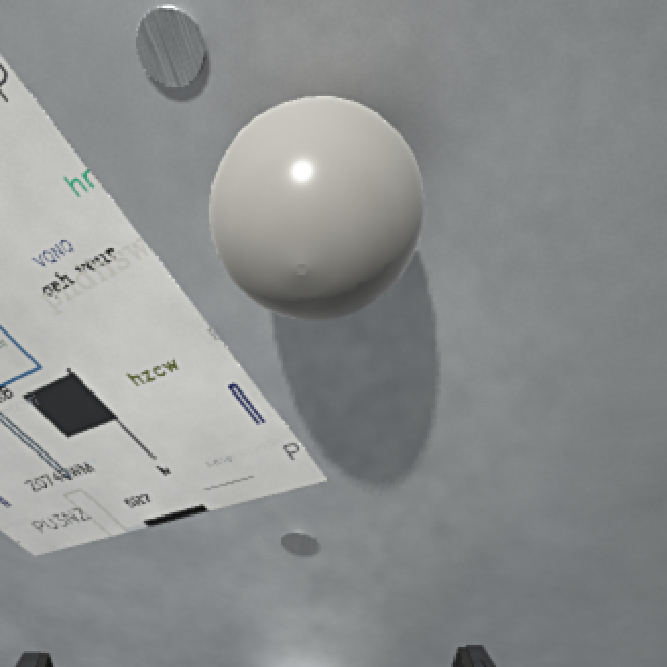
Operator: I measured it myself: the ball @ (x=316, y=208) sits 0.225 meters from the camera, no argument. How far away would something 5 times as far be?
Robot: 1.125 meters
